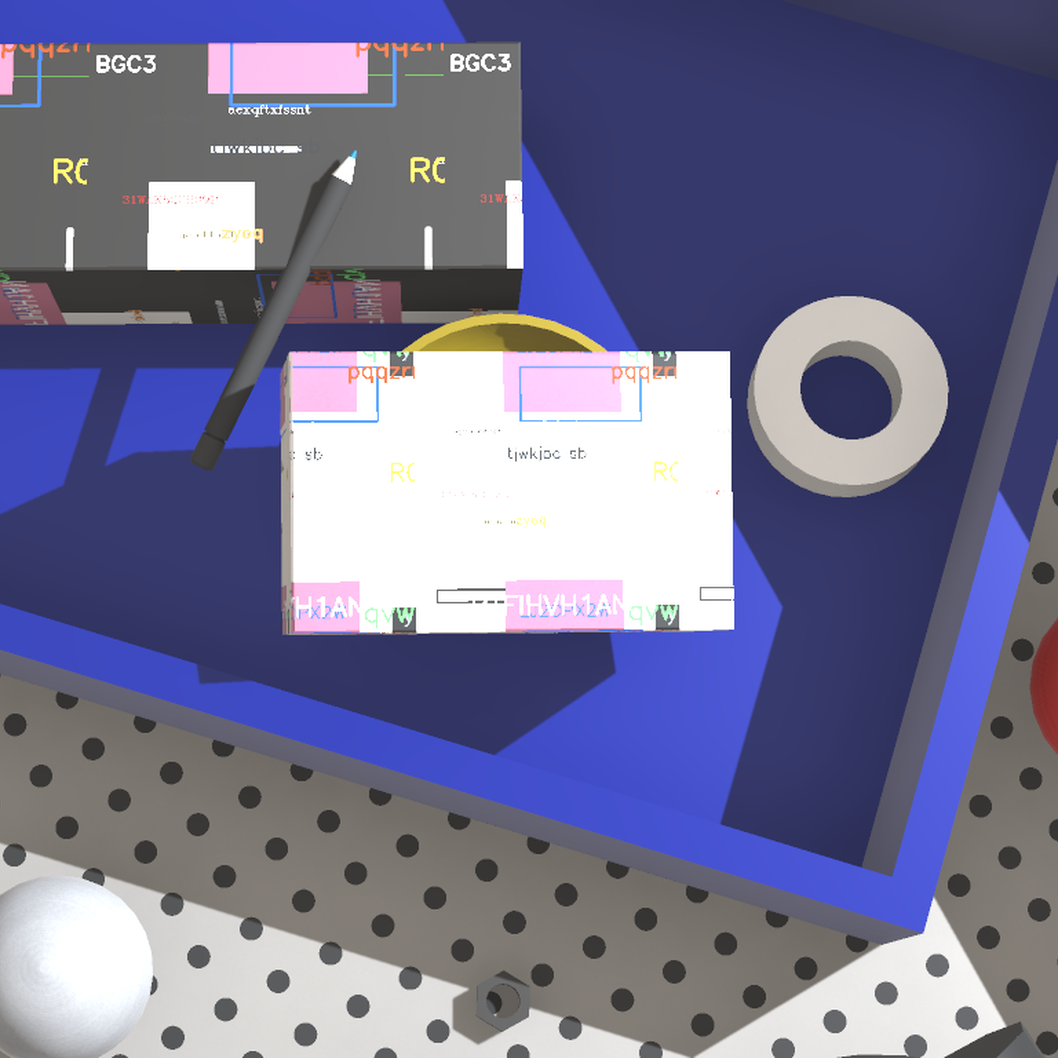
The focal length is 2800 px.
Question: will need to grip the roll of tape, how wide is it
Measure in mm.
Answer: 61 mm

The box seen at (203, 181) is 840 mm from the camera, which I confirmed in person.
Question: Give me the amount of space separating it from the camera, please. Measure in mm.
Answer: 840 mm

